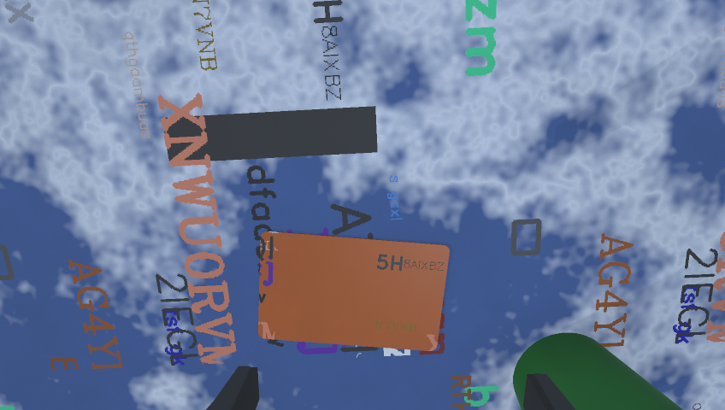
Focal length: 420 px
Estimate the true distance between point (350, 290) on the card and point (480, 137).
9 cm
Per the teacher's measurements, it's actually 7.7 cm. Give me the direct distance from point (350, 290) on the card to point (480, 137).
7.7 cm
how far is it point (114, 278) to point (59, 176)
4.4 cm
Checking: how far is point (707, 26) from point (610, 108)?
4 cm
